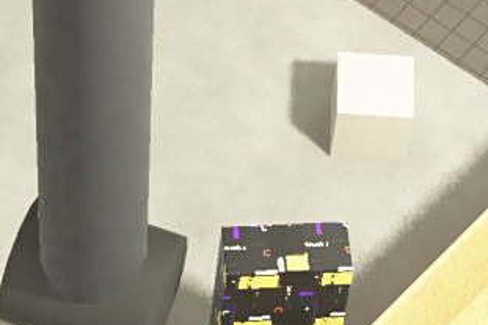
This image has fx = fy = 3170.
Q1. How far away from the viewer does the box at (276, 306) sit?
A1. 2.17 m

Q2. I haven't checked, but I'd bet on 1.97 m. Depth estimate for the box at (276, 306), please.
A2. 2.17 m

